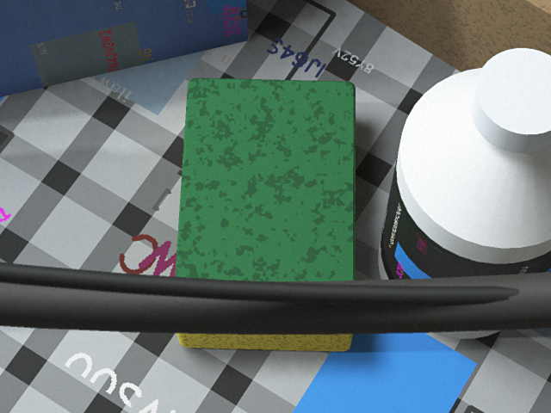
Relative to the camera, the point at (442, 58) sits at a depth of 534 mm.
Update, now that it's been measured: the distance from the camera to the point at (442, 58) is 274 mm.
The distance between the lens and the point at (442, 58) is 274 mm.
